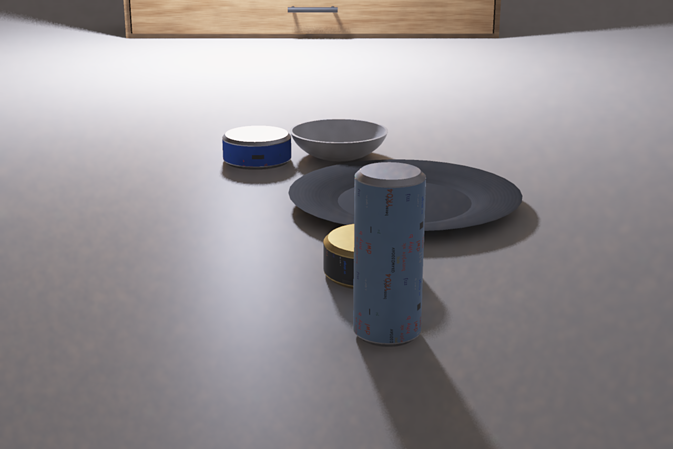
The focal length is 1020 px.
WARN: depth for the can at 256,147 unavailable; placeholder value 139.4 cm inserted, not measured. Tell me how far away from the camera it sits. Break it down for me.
Real span ~ 8.3 cm
Edges: (222, 148), (291, 146)
Apparent span = sqrt((291 - 222)**2 + (148 - 146)**2) = 69 px
Distance = focal length * real span / apparent span = 1020 * 8.3 / 69 = 122.7 cm
